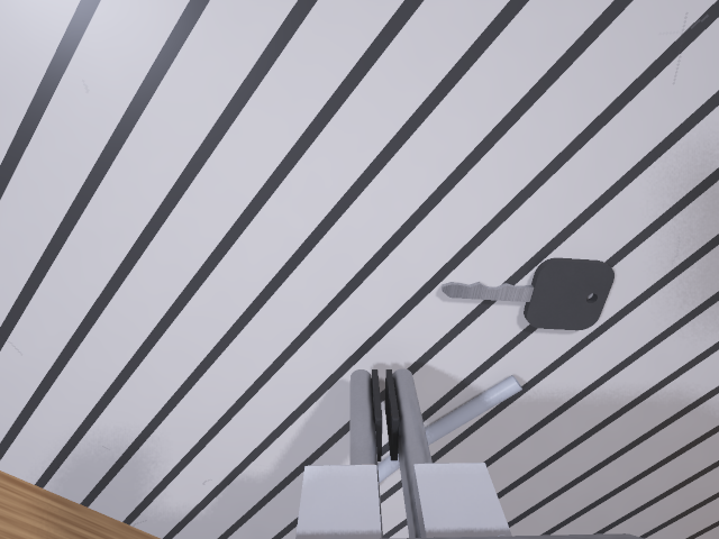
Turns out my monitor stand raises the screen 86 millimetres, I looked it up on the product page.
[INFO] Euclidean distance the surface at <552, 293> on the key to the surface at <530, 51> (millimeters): 79
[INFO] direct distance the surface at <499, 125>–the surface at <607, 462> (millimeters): 164
